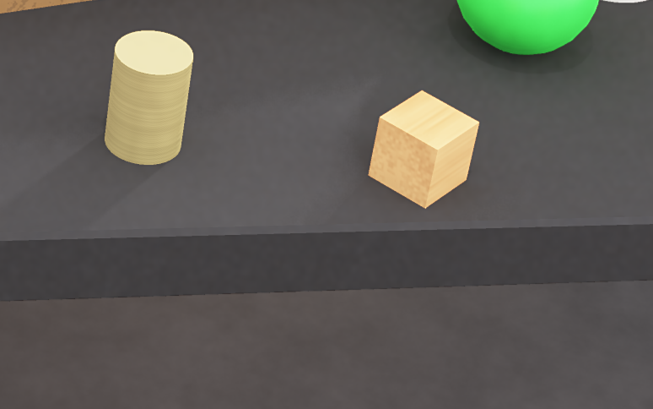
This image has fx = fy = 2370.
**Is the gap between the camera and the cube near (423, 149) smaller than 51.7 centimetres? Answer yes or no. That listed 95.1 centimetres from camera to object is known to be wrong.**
No.

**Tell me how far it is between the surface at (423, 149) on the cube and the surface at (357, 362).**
112.4 centimetres.

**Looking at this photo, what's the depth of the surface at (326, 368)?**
193 centimetres.

